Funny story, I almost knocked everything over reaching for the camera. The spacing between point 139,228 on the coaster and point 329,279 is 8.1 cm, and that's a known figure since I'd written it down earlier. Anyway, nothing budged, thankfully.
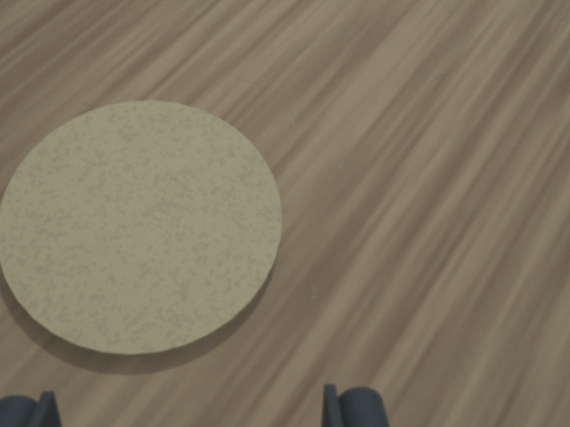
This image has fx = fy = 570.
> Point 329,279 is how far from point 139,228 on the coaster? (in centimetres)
8.1 cm.
